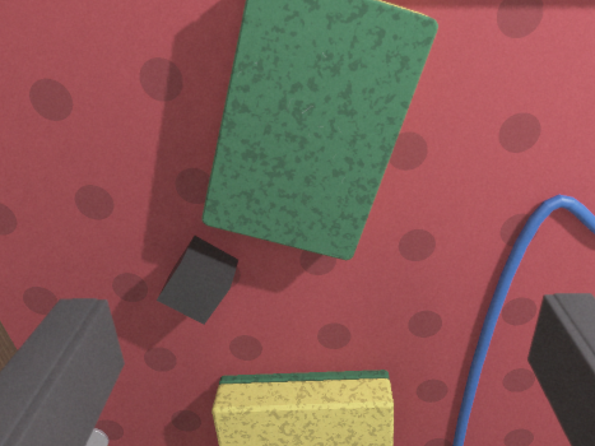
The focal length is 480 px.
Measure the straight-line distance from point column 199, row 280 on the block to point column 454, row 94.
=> ~0.147 metres
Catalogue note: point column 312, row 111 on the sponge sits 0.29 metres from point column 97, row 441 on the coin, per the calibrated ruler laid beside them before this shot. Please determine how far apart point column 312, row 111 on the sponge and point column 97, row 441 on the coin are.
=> I'll go with the given 0.29 metres.
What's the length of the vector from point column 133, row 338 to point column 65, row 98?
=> Straight line: 0.151 metres.
